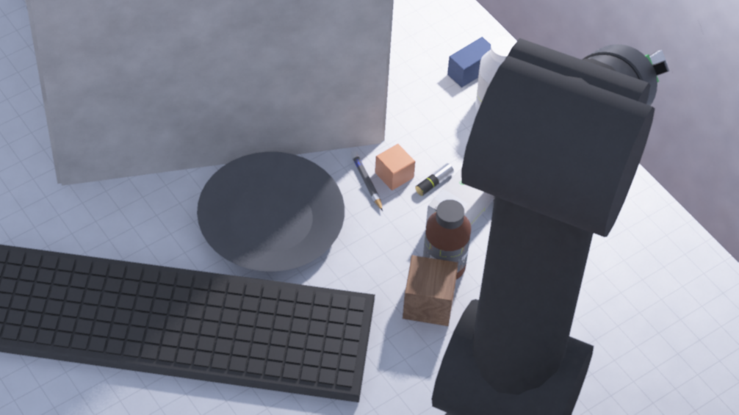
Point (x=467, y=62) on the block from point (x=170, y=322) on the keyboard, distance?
approximately 0.49m
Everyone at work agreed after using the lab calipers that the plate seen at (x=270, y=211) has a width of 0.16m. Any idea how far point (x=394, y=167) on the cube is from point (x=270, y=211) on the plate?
approximately 0.15m
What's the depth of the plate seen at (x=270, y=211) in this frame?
approximately 1.91m
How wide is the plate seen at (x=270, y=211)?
0.16m
